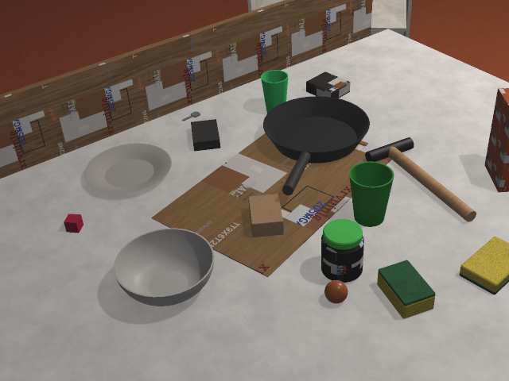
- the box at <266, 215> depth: 1351 millimeters.
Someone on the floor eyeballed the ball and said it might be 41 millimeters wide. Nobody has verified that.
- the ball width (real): 38 millimeters.
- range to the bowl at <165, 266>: 1296 millimeters.
